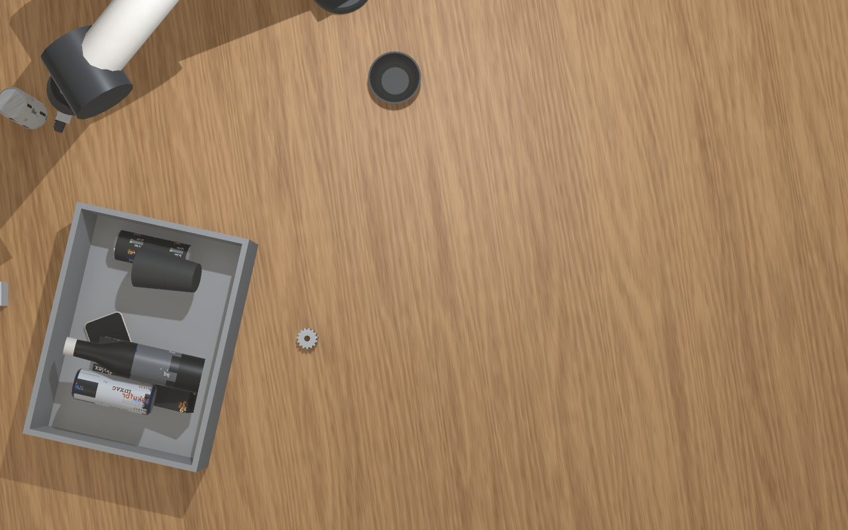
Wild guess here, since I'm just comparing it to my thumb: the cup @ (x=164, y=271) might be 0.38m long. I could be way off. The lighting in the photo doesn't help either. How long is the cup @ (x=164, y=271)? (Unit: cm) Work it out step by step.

Depth ≈ 251.4 cm
Endpoints: (132, 265), (201, 276)
Size in pixels = √((201 − 132)² + (276 − 265)²) = 70 px
Focal length ≈ 1490 px
Real size = depth × size in pixels ÷ focal length = 251.4 × 70 ÷ 1490 = 11.8 cm
